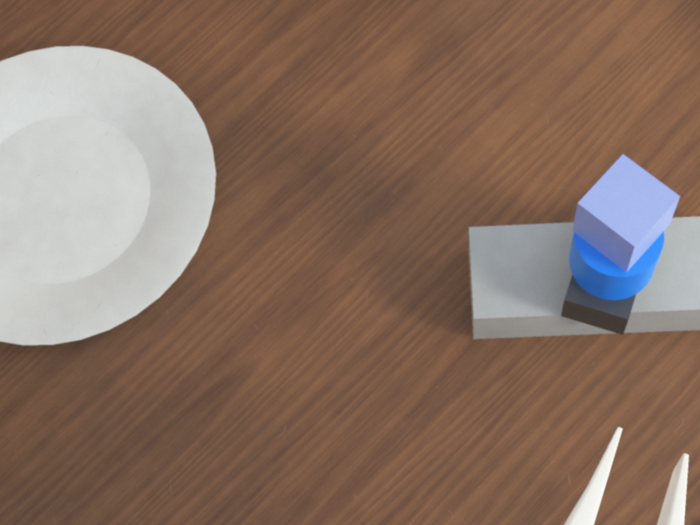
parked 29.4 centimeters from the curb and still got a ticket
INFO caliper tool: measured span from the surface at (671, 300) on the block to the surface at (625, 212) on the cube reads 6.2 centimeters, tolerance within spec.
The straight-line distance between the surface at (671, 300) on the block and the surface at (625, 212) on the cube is 6.2 centimeters.
